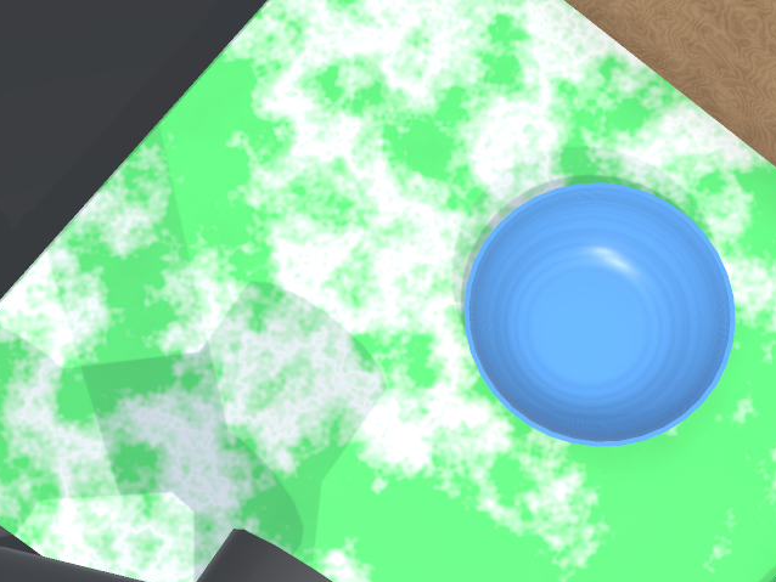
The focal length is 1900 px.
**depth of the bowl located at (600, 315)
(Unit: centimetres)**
About 115.3 cm

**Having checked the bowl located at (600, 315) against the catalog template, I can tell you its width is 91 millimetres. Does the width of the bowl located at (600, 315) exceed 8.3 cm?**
Yes

